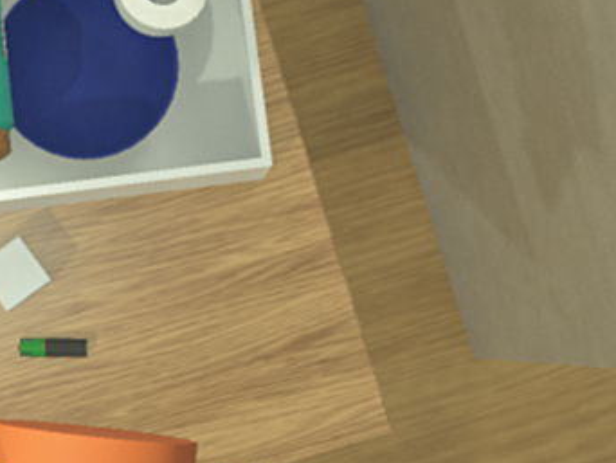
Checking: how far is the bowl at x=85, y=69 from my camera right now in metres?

Roughly 1.5 meters.

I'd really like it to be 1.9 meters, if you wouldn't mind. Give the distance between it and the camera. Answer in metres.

Somewhere near 1.5 meters.

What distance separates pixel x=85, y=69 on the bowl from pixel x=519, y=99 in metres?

It comes to 0.4 meters.

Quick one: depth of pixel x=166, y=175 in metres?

Its depth is about 1.4 meters.

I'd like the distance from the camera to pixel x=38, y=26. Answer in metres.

Pixel x=38, y=26 sits about 1.5 meters away.

